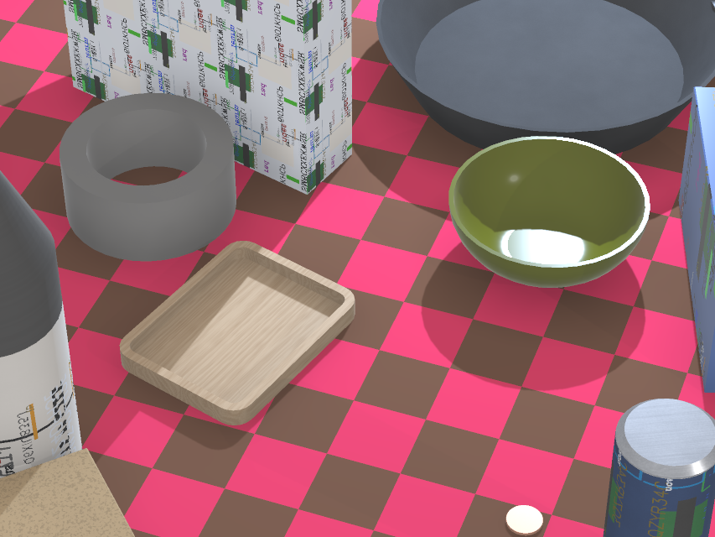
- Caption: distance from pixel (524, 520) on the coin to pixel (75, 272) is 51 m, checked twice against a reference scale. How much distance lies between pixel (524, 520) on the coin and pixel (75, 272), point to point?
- I think there's been a mix-up: it looks like 0.338 m, not 51 m.
